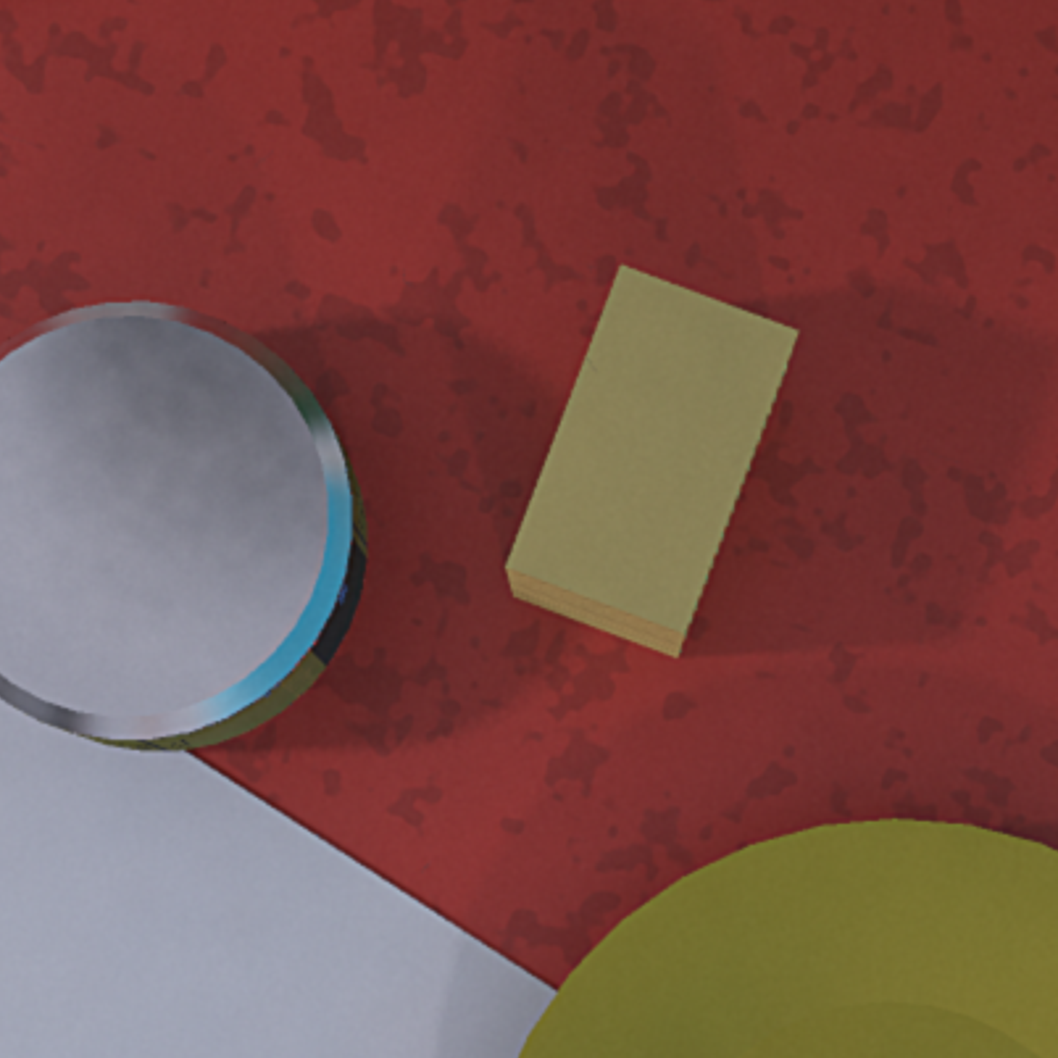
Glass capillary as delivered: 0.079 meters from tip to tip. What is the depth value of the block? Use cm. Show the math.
Physical size ~ 6.6 cm
Edge pixels: (588, 621), (709, 299)
Size in the image = sqrt((709 - 588)**2 + (621 - 299)**2) = 344 px
Focal length ~ 2070 px
Distance = focal length * physical size / size in the image = 2070 * 6.6 / 344 = 39.7 cm
